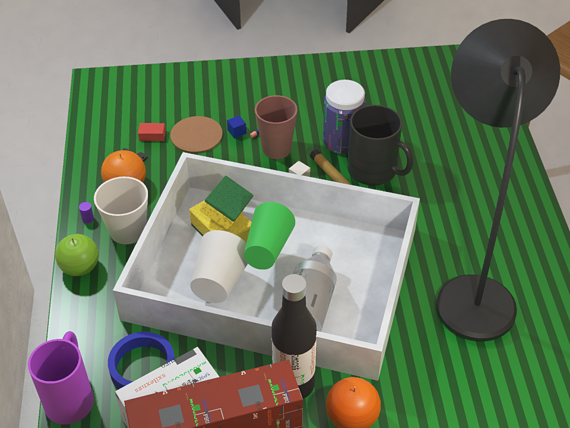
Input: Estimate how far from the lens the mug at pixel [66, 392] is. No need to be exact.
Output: 123 centimeters.
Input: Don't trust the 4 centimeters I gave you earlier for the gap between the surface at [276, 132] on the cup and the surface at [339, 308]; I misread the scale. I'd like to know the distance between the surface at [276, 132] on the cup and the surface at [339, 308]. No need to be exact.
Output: 34 centimeters.
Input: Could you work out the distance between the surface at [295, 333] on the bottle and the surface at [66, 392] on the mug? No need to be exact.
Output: 32 centimeters.
